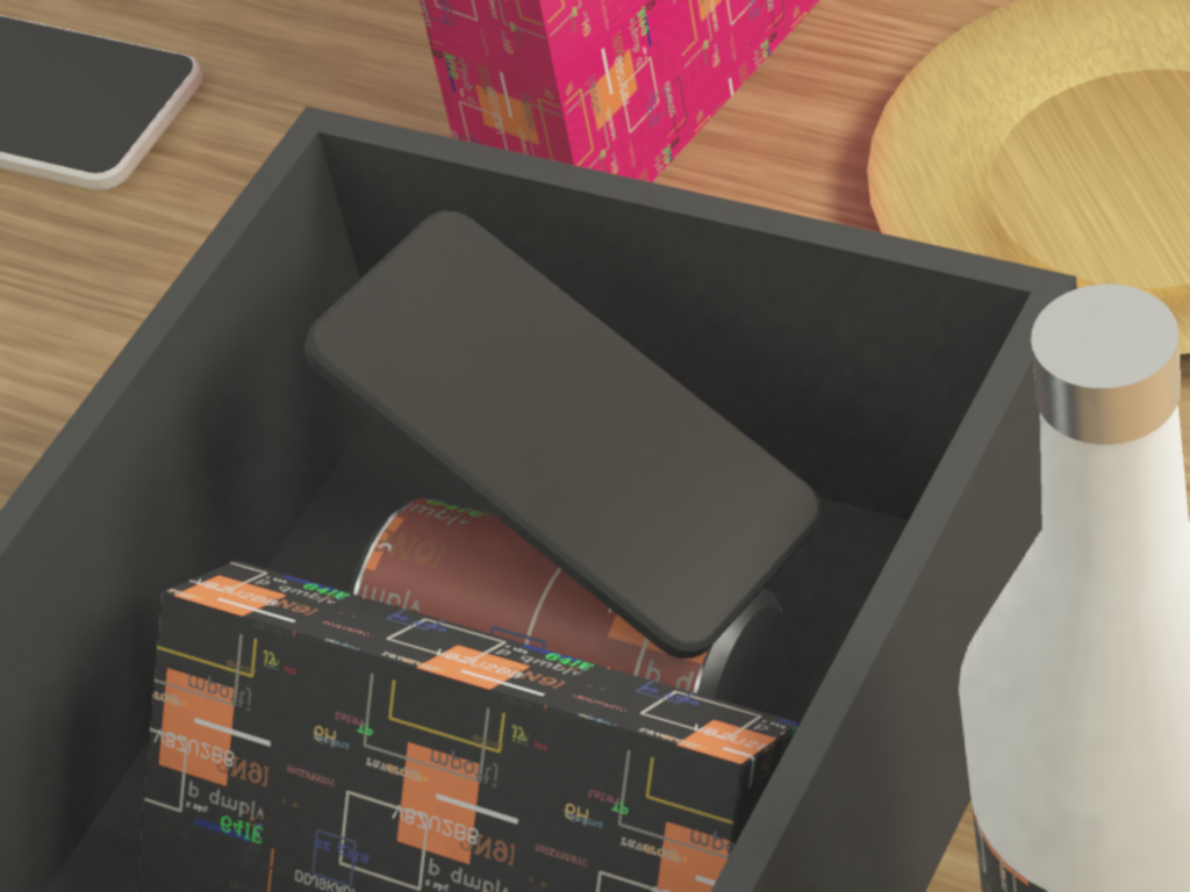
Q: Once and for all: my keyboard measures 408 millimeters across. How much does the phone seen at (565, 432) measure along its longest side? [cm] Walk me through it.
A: Distance from the camera ≈ 95.3 cm
Edge pixels: (368, 272), (761, 589)
Apparent span = √((761 - 368)² + (589 - 272)²) = 505 px
Focal length ≈ 3280 px
True span = distance from the camera × apparent span / focal length = 95.3 × 505 / 3280 = 14.7 cm
